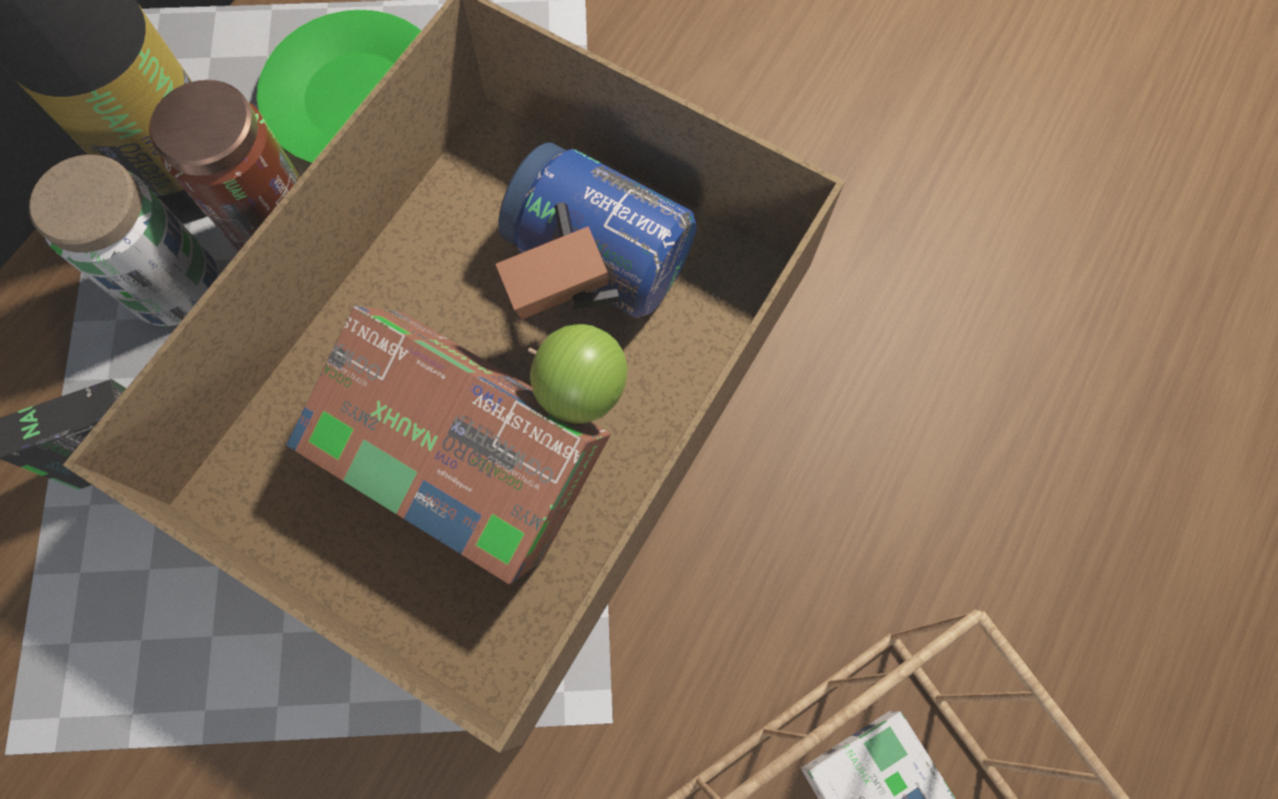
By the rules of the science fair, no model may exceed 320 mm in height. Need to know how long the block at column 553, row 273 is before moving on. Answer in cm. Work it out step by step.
Depth ≈ 56.7 cm
Endpoints: (507, 292), (599, 254)
Apparent size = sqrt((599 - 507)^2 + (292 - 254)^2) = 100 px
Focal length ≈ 920 px
Physical size = depth * apparent size / focal length = 56.7 * 100 / 920 = 6.2 cm
